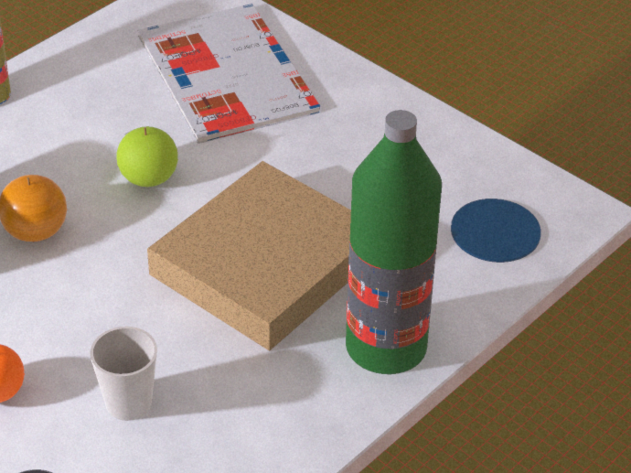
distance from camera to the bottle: 1.53 m
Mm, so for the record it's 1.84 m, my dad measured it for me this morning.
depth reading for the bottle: 1.84 m
